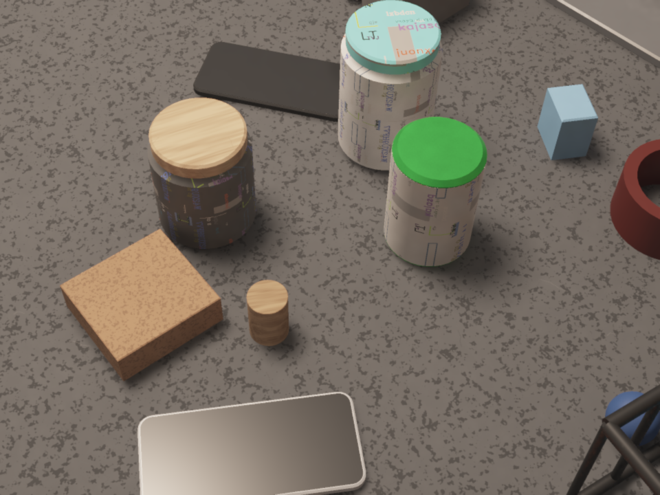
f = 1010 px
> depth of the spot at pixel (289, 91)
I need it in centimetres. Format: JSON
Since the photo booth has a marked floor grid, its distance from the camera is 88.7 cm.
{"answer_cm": 88.7}
